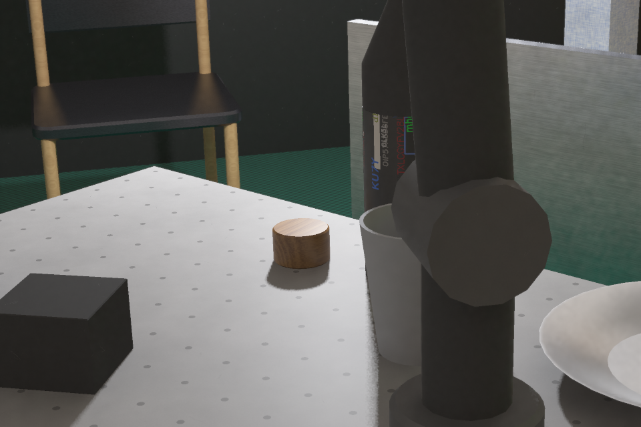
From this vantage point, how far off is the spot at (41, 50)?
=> about 284.8 cm
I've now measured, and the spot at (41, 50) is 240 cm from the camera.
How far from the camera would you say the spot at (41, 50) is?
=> 240 cm
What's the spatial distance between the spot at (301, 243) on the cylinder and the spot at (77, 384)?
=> about 23.2 cm
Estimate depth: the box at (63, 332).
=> about 72.7 cm
